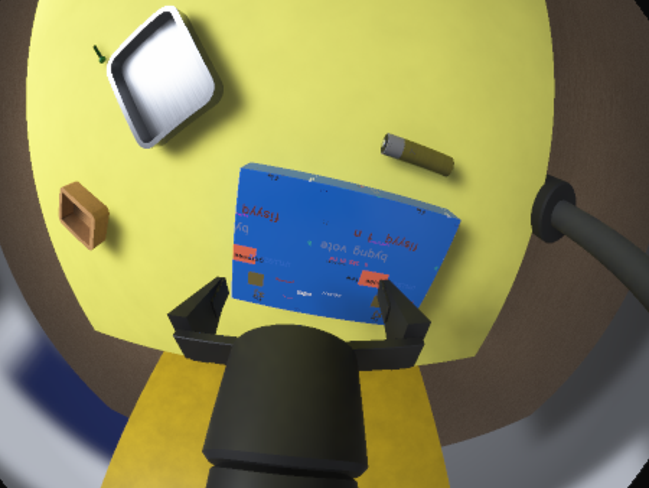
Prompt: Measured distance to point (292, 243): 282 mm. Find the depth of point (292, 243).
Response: Depth: 282 mm.

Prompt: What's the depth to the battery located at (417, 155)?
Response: That's 249 mm.

